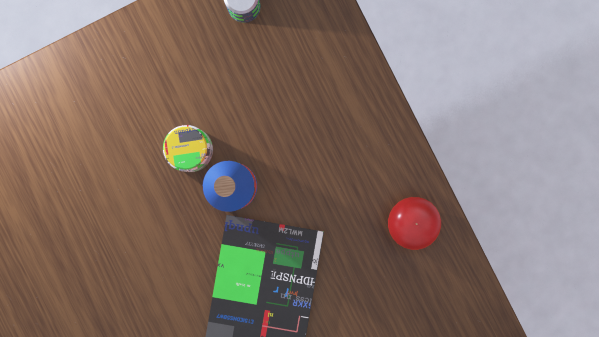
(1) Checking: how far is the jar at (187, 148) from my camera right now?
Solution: around 235 cm
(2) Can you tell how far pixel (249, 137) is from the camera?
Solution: around 247 cm
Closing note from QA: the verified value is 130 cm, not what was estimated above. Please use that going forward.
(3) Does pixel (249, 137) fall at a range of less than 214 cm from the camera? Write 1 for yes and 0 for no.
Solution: 1
